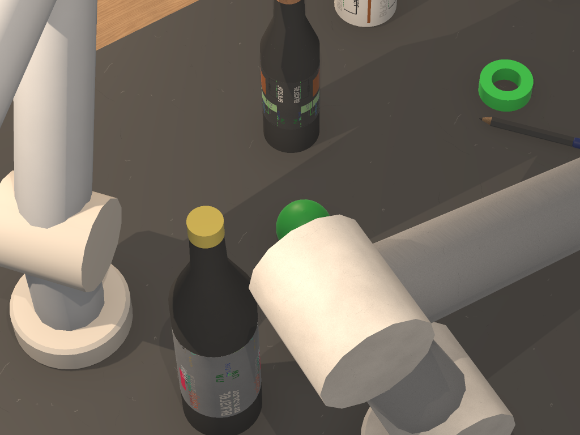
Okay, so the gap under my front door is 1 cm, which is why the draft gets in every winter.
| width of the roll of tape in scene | 6 cm. |
